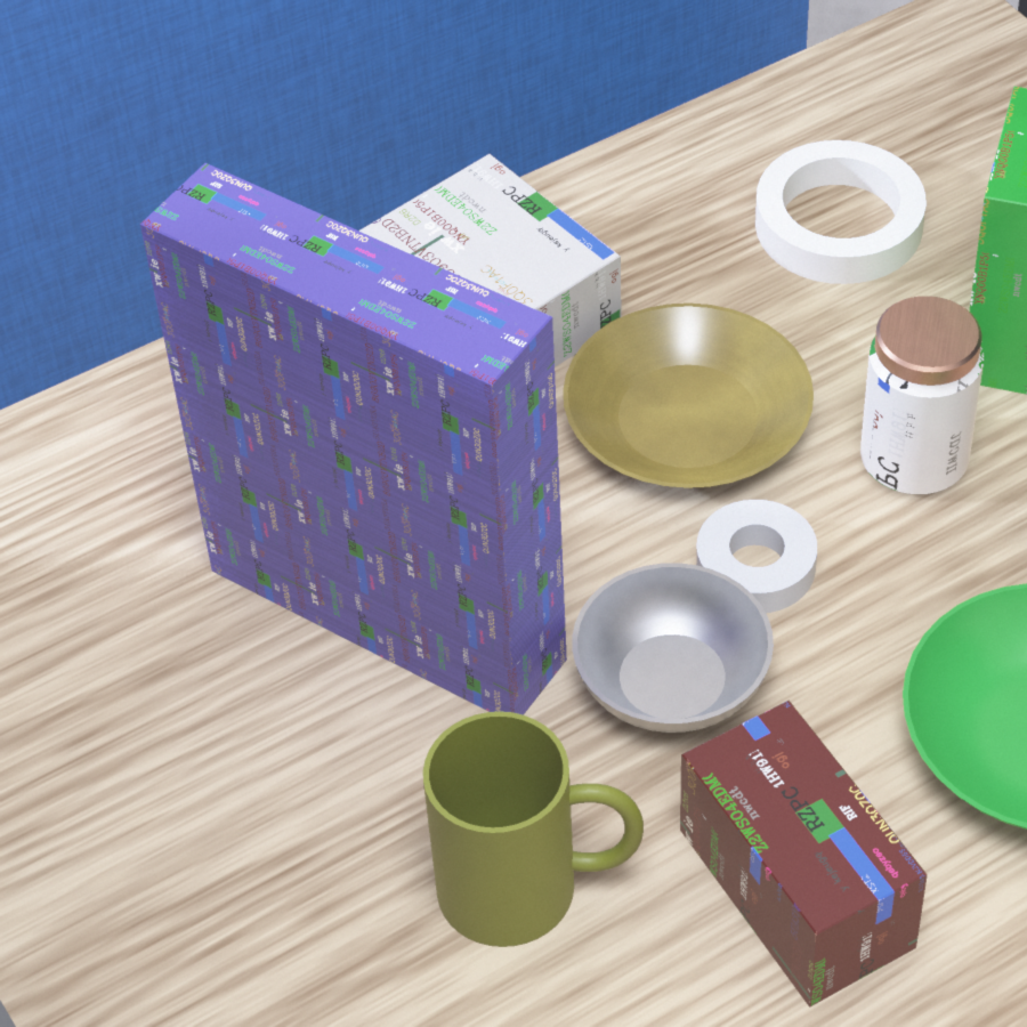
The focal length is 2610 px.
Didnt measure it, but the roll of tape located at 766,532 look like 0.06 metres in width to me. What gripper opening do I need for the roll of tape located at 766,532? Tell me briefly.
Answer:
I'd put it at 0.07 metres.
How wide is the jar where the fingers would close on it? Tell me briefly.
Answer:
Maybe 0.06 metres.
